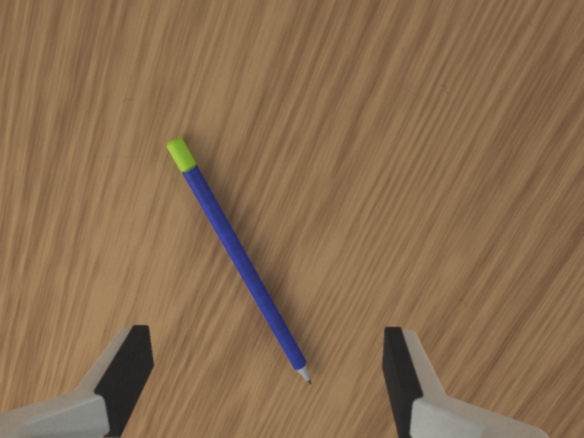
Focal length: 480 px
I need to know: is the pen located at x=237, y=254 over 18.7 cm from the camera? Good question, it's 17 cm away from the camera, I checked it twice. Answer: No.
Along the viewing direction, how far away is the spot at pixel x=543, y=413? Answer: The camera is 20 cm from the spot at pixel x=543, y=413.
